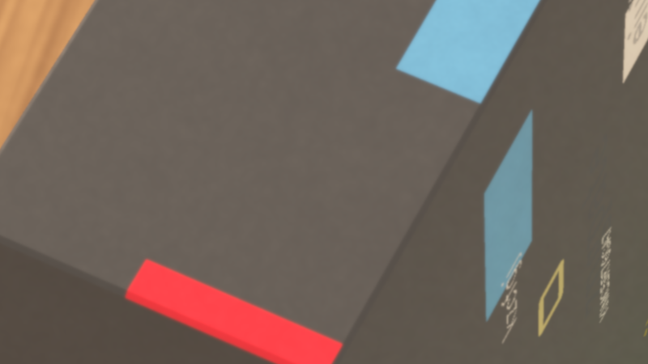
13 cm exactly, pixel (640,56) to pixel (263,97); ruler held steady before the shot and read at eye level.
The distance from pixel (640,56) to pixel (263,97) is 13 cm.
